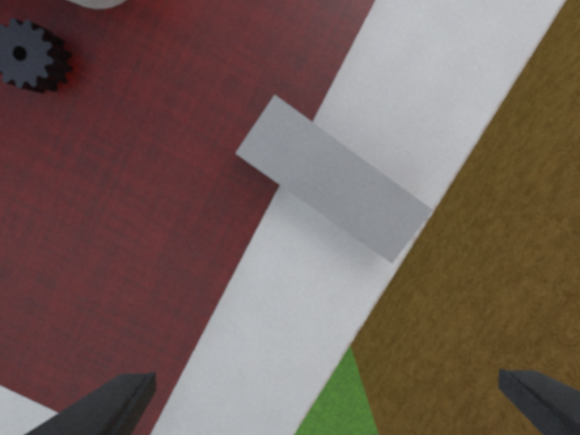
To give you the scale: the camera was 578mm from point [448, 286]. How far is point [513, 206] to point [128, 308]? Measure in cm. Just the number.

45.1

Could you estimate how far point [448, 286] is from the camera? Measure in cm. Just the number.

57.8

